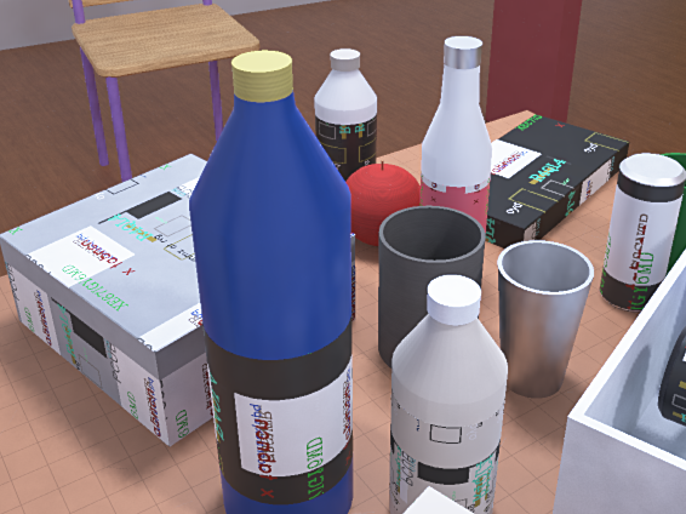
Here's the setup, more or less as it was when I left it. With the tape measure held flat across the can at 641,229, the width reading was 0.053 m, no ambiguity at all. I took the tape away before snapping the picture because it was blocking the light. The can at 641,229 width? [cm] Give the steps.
Real size ~ 5.3 cm, as given
So the width is 5.3 cm.
